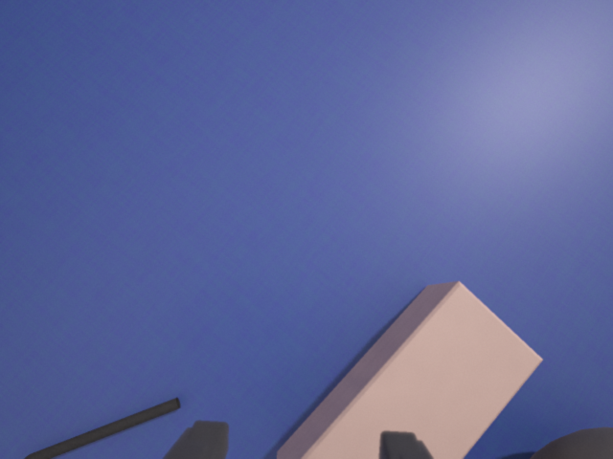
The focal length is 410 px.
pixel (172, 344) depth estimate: 14 centimetres
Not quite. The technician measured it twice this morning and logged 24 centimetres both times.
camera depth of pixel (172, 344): 24 centimetres
